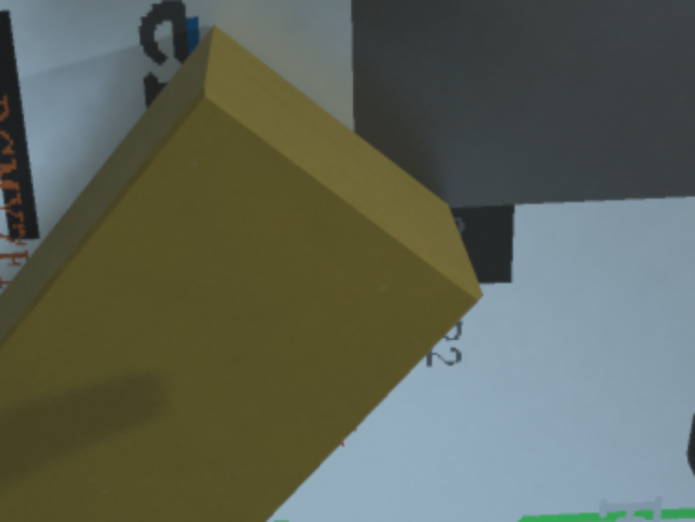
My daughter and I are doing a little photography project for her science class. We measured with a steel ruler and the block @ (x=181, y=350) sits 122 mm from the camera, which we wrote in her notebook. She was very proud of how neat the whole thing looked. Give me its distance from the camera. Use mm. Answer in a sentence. The depth is 122 mm.
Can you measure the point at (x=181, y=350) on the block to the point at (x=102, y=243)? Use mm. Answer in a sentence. I get 15 mm.
